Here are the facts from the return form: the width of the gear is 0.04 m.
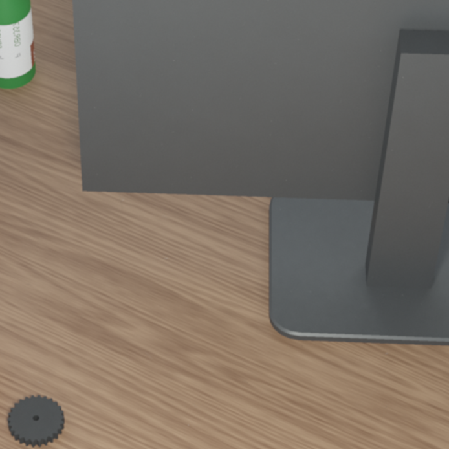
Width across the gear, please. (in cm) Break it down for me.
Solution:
True span = 4.0 cm (your figure)
Answer: 4.0 cm
